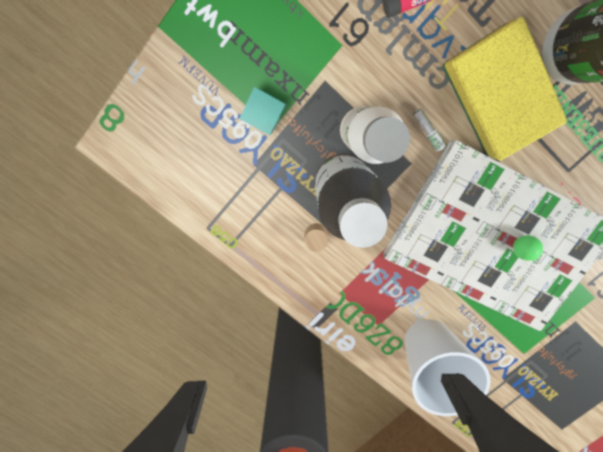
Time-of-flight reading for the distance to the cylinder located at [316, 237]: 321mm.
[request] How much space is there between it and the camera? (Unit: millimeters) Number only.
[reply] 321
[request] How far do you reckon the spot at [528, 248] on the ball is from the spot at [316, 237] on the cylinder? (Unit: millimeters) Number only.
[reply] 173
